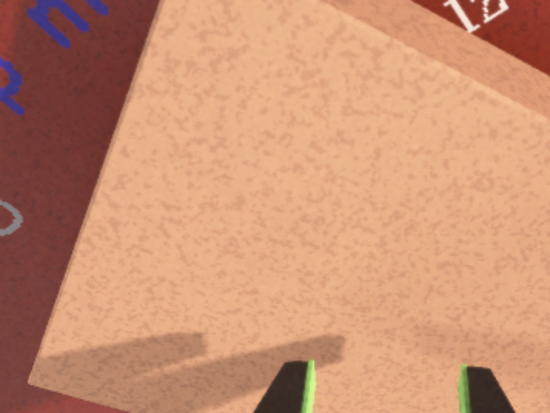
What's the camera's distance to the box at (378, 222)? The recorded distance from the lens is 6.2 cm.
From what you told me, 6.2 cm.
